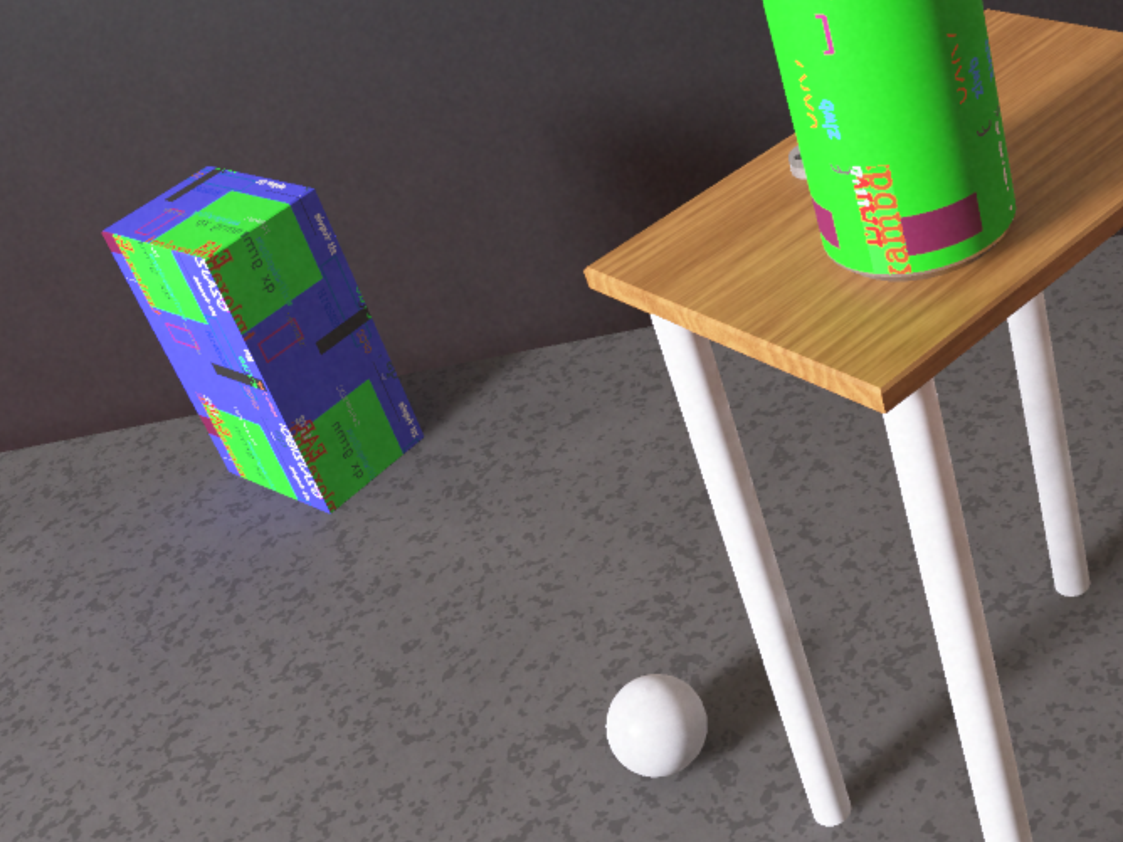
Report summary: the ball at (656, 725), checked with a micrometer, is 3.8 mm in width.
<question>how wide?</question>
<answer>About 3.8 centimetres, going by the photo. Is 3.8 mm a typo?</answer>
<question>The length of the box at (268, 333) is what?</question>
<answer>18.3 centimetres</answer>
